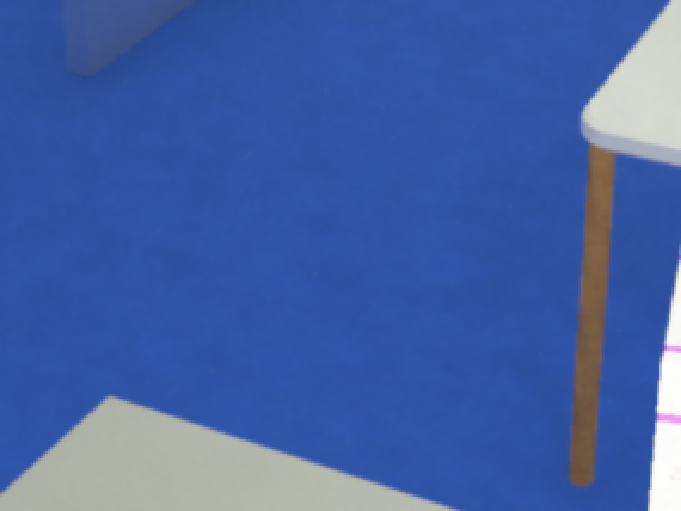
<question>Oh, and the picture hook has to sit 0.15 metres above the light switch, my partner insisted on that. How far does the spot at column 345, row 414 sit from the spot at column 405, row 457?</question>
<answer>Just about 0.11 metres.</answer>
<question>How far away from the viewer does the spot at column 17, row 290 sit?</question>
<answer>Close to 3.33 metres.</answer>
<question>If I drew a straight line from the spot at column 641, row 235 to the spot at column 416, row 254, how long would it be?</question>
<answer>I'd say 0.3 metres.</answer>
